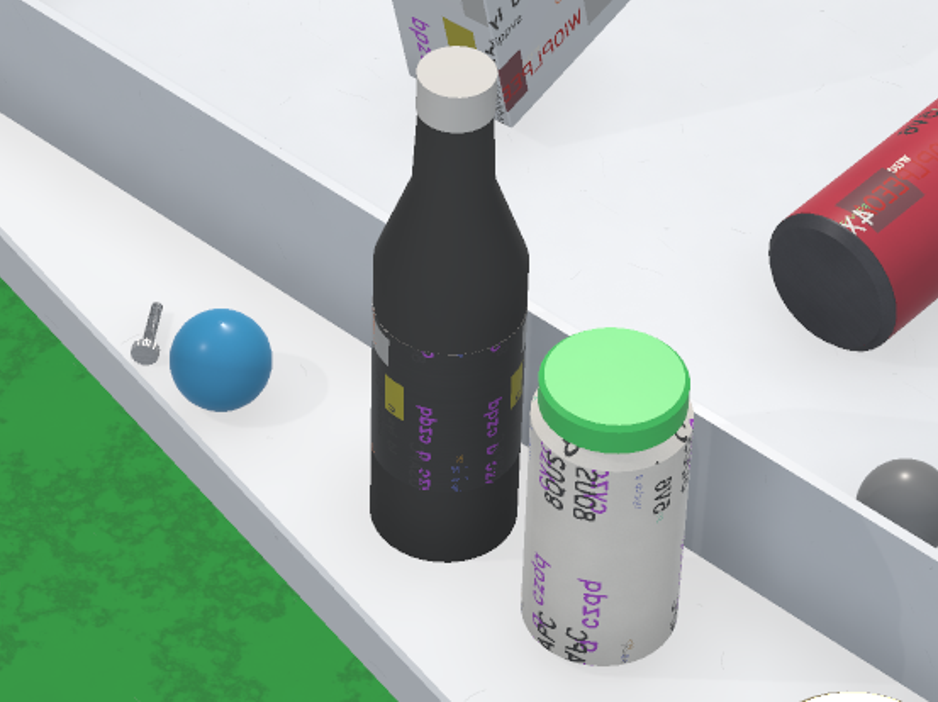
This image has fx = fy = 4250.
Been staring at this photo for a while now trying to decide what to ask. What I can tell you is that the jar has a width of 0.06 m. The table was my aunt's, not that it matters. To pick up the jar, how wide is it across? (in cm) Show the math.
Real span = 6.0 cm (your figure)
No estimate is needed, so the answer is 6.0 cm.
